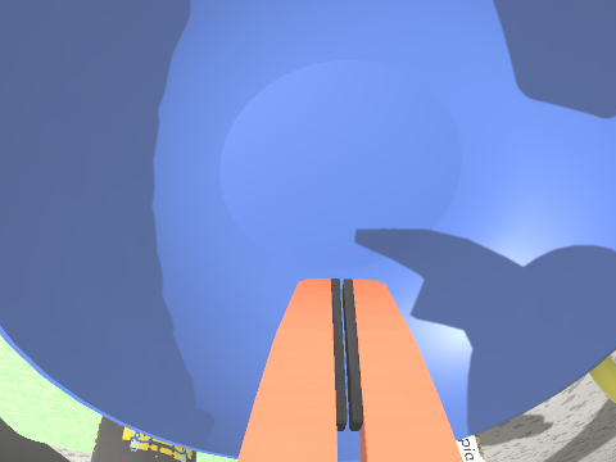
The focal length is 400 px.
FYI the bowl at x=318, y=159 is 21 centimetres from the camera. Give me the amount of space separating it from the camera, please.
21 centimetres.
